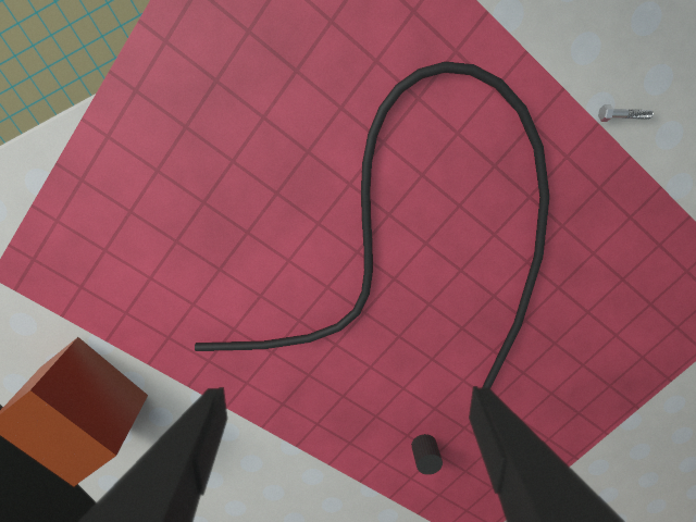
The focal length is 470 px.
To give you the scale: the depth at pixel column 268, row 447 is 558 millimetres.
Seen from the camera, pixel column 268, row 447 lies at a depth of 558 millimetres.
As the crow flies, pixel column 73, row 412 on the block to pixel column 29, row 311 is 121 millimetres.
